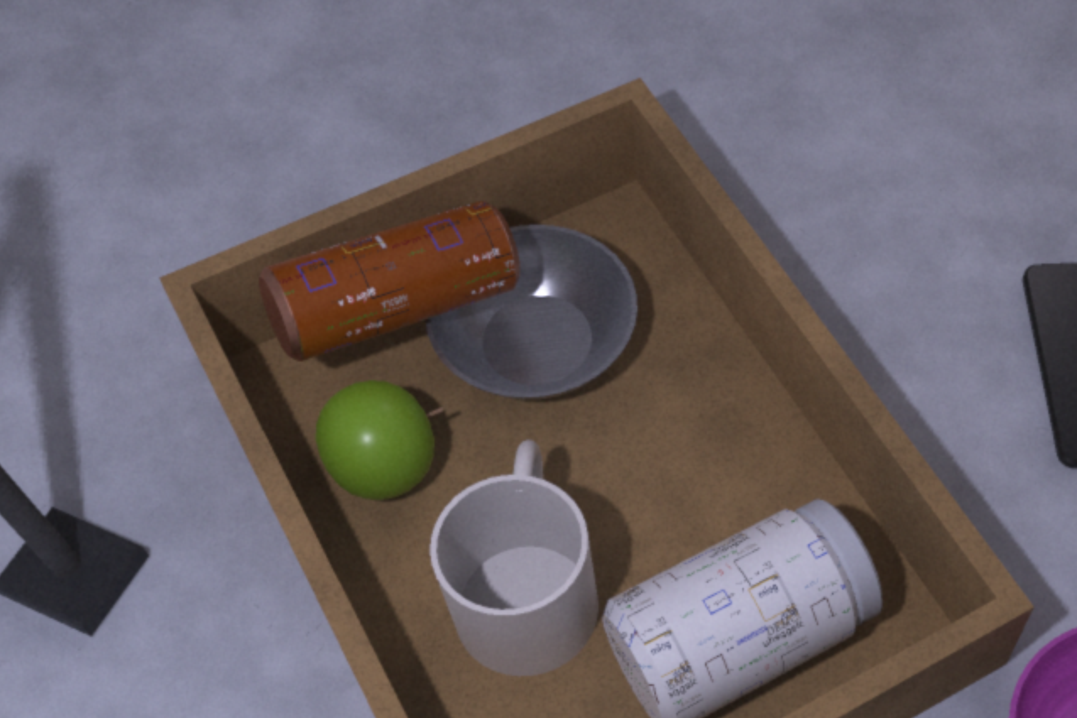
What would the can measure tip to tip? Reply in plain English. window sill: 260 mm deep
The true length of the can, not its pixel size, is 138 mm.
